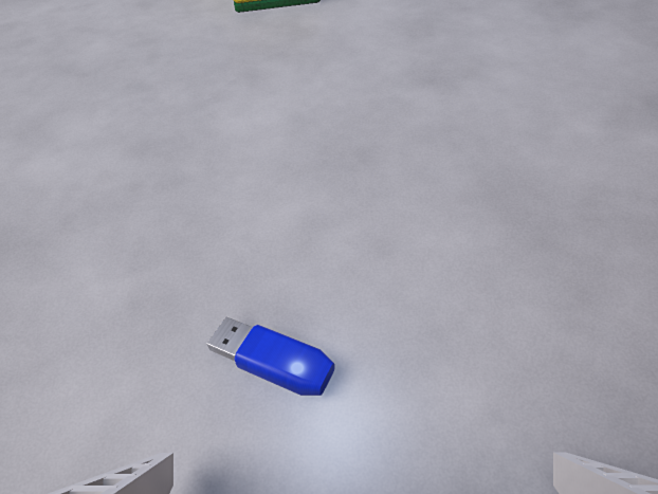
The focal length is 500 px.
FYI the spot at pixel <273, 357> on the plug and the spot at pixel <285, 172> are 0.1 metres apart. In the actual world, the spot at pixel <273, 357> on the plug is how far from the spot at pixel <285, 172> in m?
0.1 metres
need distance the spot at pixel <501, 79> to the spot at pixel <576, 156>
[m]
0.069 metres
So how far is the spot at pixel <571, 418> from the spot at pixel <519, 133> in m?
0.14 metres
